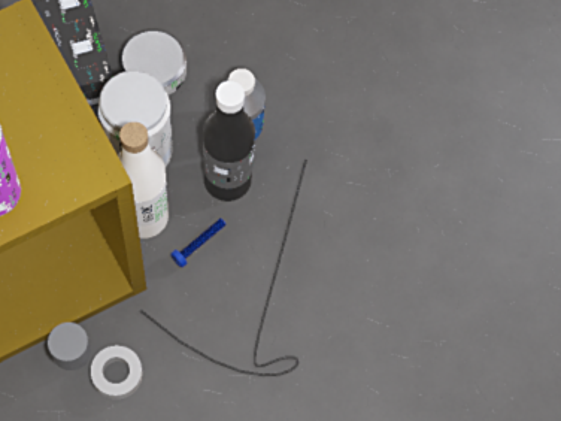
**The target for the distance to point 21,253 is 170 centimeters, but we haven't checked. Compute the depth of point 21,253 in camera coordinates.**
152 centimeters

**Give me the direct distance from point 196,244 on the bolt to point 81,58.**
27 centimeters

